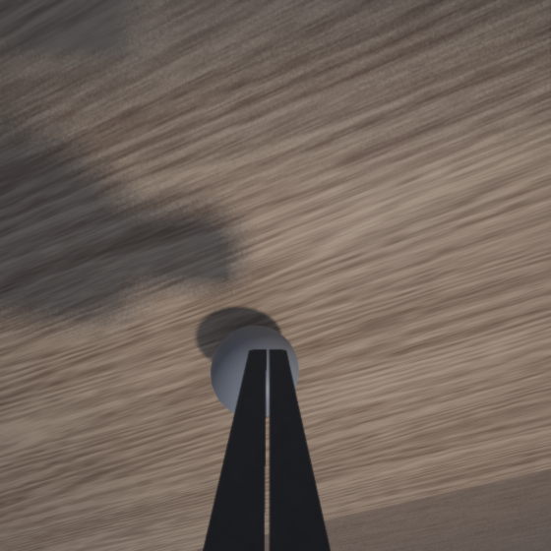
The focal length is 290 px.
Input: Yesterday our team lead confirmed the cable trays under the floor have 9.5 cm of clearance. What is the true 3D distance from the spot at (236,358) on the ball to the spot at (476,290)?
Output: About 13.2 cm.
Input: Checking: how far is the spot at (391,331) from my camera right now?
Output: About 17 cm.
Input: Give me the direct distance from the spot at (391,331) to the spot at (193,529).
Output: About 26.3 cm.
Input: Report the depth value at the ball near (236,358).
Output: About 13.2 cm.
